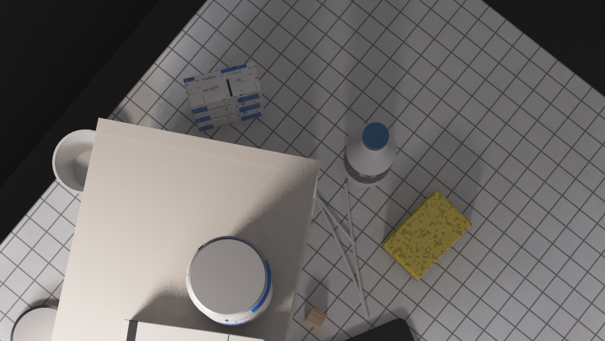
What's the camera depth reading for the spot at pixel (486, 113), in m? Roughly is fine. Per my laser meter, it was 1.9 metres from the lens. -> 1.9 metres, going by the figure you gave.
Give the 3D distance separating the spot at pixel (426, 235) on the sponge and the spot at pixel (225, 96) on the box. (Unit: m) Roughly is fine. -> 0.3 metres
